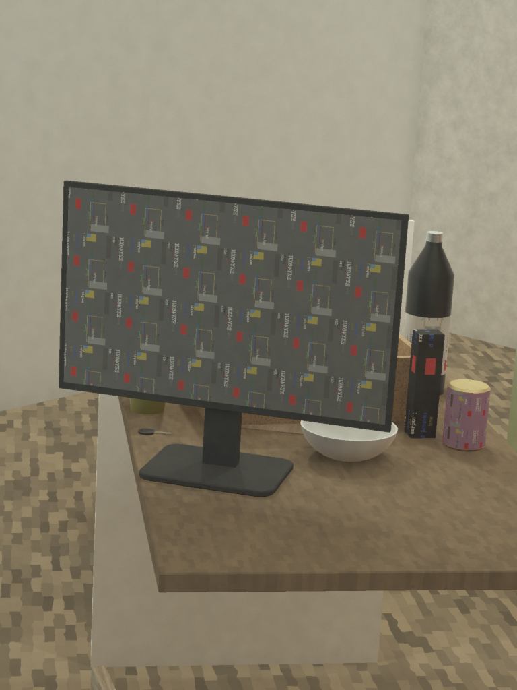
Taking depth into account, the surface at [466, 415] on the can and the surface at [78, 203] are 0.75 meters apart.
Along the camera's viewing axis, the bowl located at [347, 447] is 2.47 meters out.
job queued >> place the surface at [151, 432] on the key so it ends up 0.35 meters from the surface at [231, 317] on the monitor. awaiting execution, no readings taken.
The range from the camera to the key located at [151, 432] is 2.61 meters.
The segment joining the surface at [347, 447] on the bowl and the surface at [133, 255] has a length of 0.47 meters.
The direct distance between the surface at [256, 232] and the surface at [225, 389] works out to 0.26 meters.
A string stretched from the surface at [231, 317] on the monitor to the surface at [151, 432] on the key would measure 0.34 meters.
